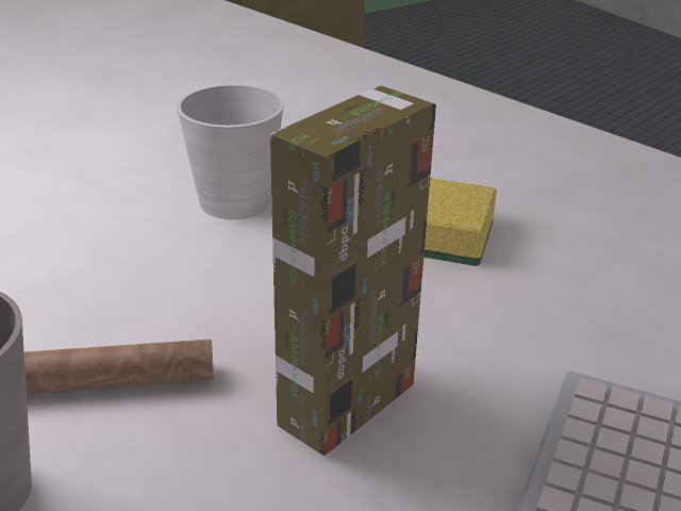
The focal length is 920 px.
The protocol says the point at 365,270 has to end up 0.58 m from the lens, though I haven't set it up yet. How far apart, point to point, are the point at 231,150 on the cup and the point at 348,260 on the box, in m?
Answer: Roughly 0.26 m in a straight line.
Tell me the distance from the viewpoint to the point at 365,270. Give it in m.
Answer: I'd say 0.478 m.
